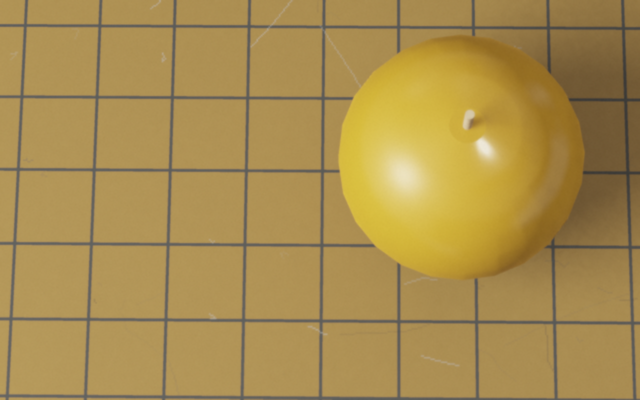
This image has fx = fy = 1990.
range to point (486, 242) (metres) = 0.544
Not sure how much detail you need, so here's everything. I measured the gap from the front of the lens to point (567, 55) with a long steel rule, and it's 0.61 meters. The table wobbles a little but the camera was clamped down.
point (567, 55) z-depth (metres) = 0.61
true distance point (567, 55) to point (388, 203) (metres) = 0.098
